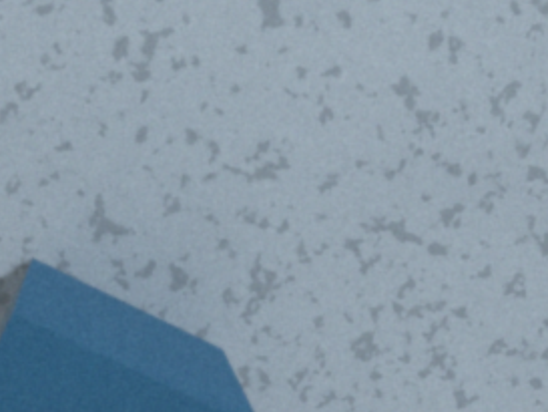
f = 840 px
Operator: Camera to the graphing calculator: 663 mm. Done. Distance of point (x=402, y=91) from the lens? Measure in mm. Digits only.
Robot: 184
